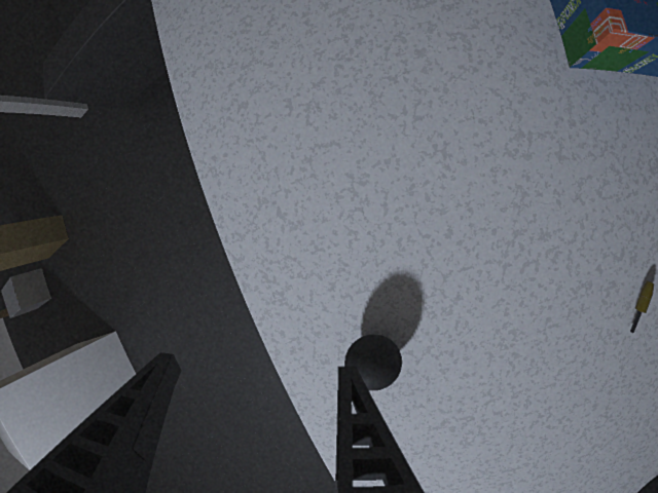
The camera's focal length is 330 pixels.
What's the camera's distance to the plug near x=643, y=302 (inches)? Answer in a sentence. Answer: I'd say 6.2 inches.
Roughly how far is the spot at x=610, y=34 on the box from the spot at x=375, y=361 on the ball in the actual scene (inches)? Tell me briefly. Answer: Estimated: 9.3 inches.
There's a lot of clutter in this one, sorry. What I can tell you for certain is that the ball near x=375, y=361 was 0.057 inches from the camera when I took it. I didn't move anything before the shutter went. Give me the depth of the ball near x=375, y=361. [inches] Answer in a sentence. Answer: About 7.8 inches, going by the photo. Is 0.057 inches a typo?
